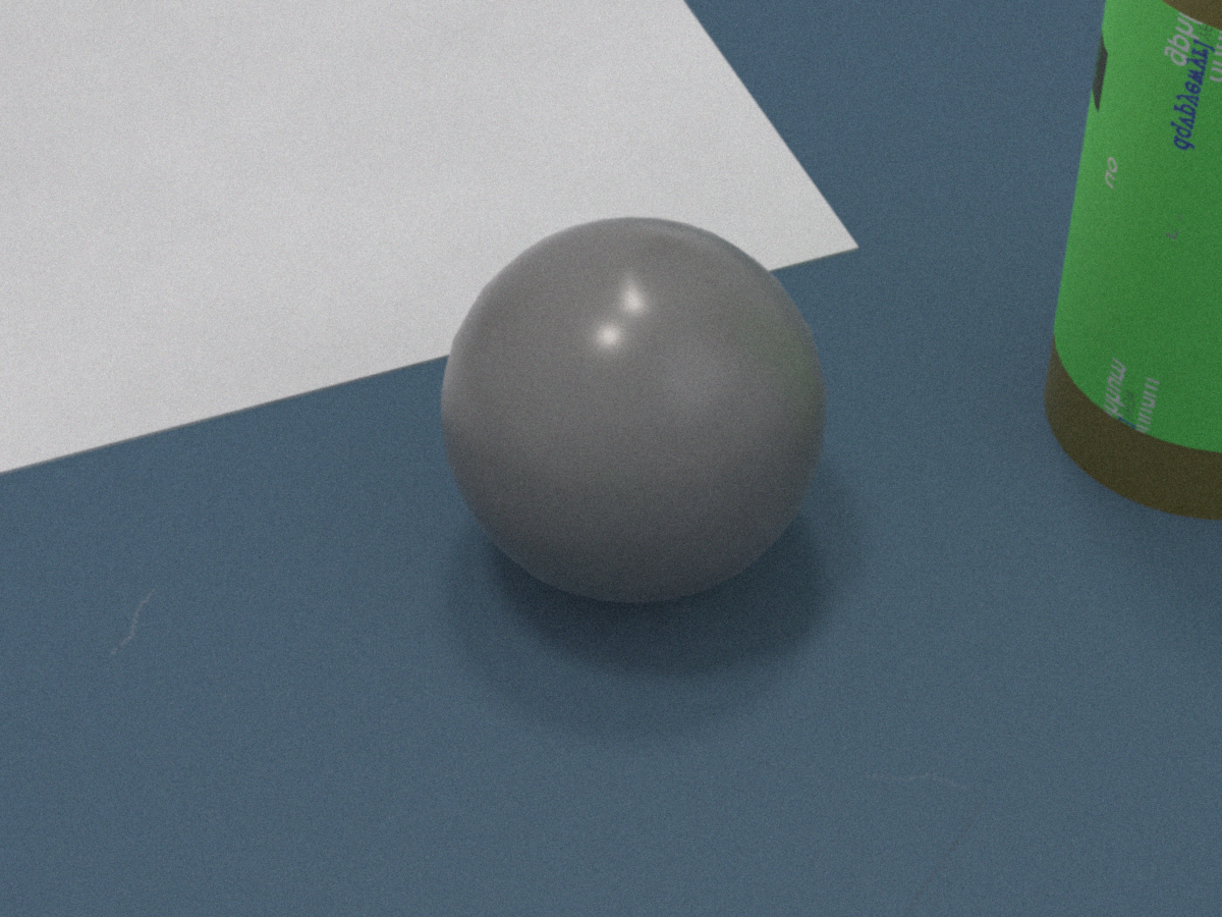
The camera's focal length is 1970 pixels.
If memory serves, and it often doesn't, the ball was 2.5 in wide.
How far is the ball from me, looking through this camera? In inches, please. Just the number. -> 10.3
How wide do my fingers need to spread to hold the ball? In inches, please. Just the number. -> 2.2
